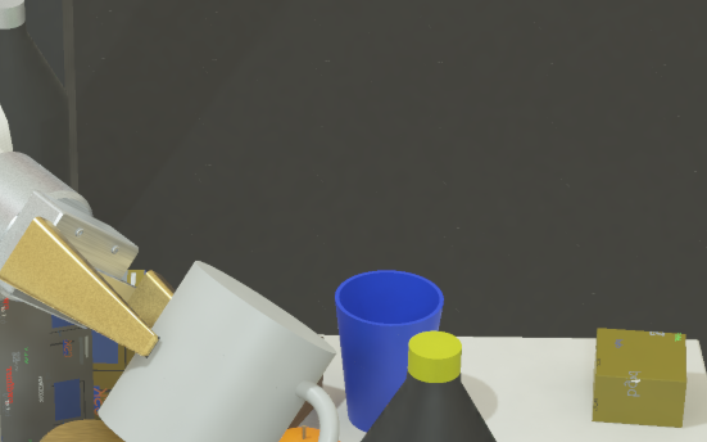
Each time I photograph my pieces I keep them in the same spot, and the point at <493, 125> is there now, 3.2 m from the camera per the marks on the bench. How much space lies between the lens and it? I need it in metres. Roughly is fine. Seen from the camera, the point at <493, 125> lies at a depth of 3.2 m.
